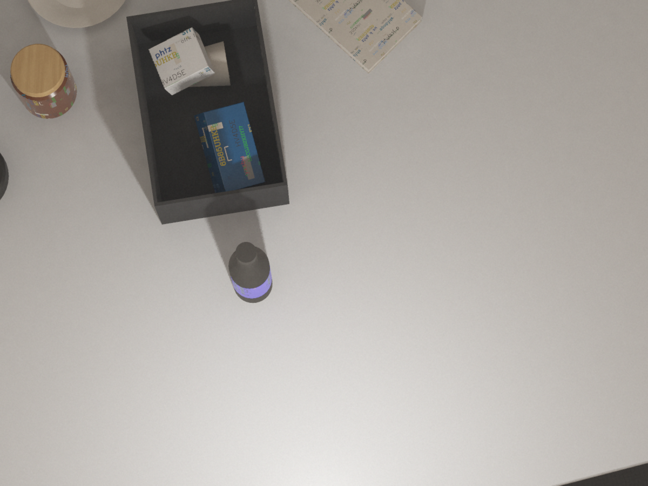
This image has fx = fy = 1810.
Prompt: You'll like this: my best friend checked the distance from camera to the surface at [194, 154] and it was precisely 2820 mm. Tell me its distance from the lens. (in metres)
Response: 2.82 m

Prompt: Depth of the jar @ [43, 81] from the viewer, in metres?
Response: around 2.72 m

